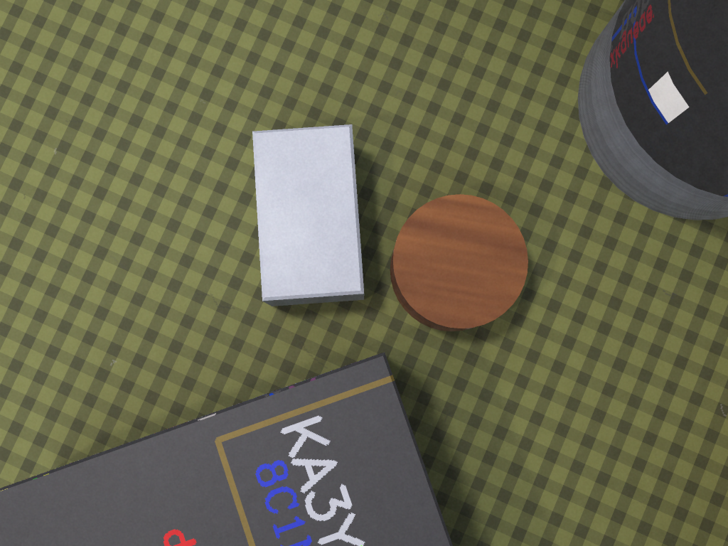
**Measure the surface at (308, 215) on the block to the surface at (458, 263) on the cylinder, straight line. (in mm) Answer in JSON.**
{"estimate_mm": 52}

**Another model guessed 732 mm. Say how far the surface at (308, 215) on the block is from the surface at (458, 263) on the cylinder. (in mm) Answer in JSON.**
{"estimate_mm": 52}

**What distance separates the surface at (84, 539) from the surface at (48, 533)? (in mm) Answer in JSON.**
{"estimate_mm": 10}

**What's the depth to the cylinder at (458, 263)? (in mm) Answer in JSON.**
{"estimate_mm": 270}

